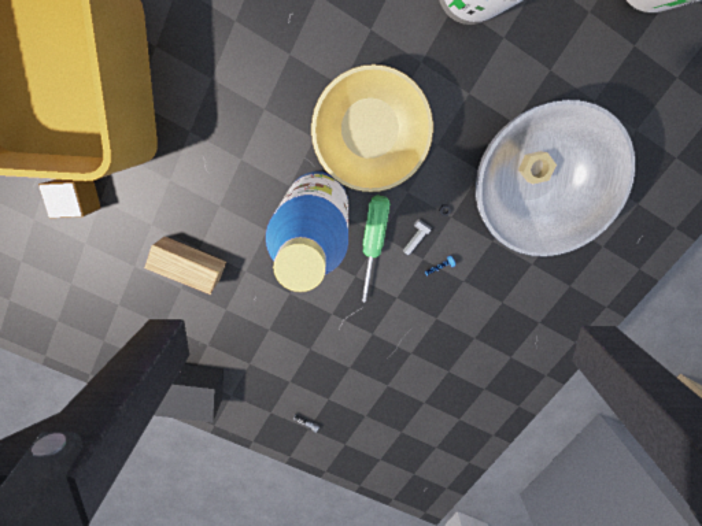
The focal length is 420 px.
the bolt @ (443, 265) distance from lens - 42.2cm
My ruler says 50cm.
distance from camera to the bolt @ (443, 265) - 50cm
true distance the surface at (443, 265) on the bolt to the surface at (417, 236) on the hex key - 4.9cm
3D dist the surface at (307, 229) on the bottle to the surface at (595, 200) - 32.9cm
